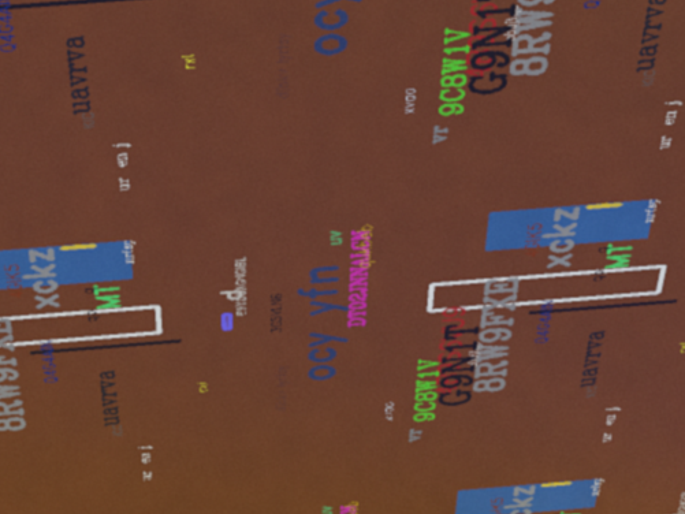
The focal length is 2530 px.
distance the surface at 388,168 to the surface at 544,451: 6.9 centimetres
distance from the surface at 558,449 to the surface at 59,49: 10.9 centimetres
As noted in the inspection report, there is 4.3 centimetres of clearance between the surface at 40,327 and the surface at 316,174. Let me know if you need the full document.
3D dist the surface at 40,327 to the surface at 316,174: 4.3 centimetres
